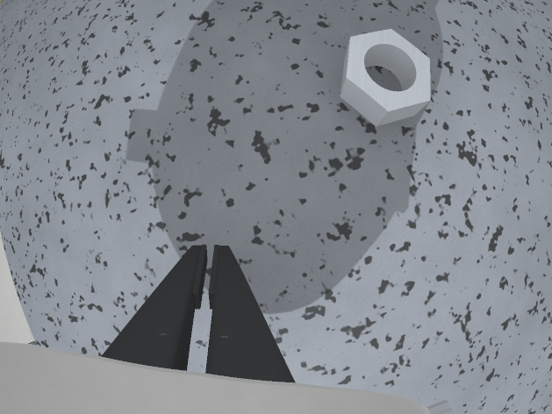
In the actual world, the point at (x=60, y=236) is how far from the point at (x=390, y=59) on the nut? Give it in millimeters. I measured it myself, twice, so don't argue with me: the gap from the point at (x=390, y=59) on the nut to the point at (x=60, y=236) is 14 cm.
140 millimetres
